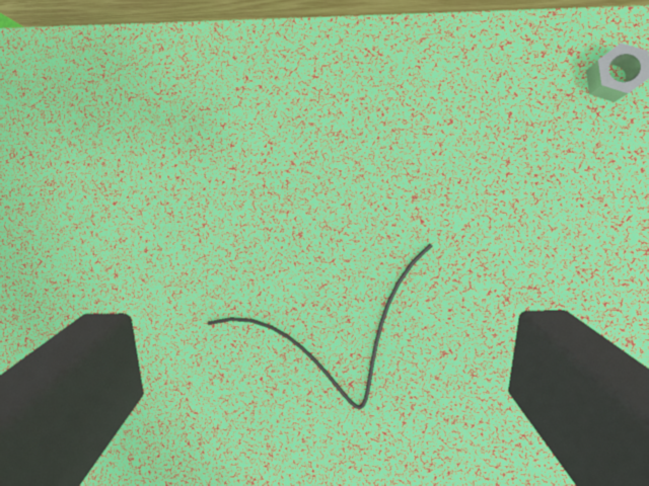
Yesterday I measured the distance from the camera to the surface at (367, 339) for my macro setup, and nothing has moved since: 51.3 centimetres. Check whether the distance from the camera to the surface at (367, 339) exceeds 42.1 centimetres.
yes
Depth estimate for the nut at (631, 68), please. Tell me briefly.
Depth: 45.1 centimetres.
